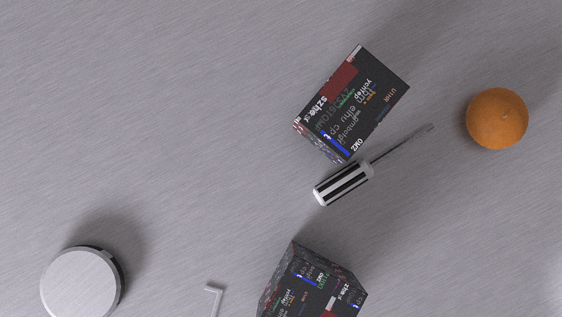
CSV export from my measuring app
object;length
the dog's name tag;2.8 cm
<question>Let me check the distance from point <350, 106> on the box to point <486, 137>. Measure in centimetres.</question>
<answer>19.2</answer>
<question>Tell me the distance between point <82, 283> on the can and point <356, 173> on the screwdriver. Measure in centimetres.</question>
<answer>30.8</answer>
